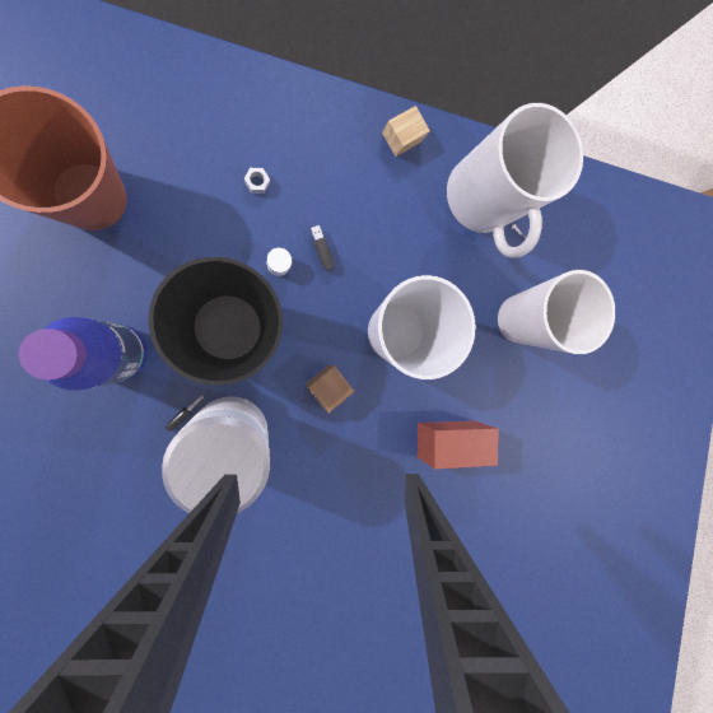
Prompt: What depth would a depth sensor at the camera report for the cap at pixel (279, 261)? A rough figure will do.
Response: Maybe 37 cm.

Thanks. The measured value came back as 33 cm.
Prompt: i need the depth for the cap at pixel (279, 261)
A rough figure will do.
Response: It's 33 cm, as stated.

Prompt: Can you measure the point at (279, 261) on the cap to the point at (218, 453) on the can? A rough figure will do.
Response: Straight line: 16 cm.

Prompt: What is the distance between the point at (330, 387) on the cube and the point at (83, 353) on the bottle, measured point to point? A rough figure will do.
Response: It comes to 17 cm.

